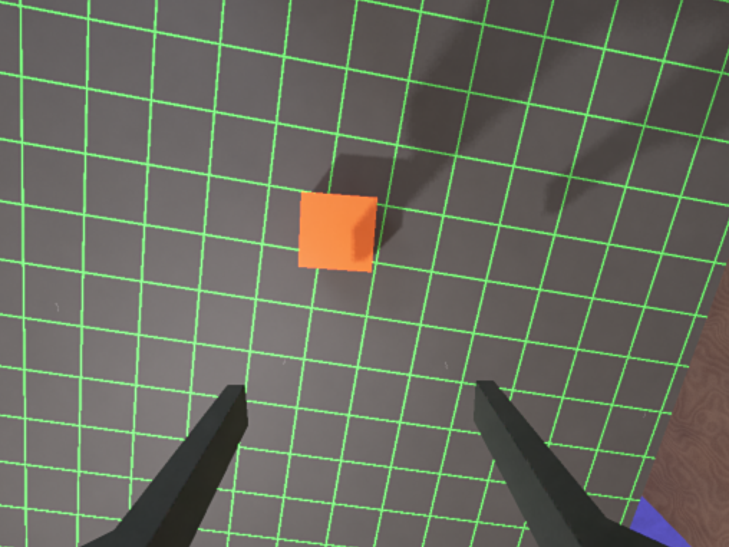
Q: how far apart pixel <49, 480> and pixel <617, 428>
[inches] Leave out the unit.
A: 13.2
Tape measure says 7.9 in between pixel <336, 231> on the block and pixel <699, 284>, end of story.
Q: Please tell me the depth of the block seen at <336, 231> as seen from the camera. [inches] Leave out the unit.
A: 6.1
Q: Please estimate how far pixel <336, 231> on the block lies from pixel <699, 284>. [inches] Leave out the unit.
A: 7.9
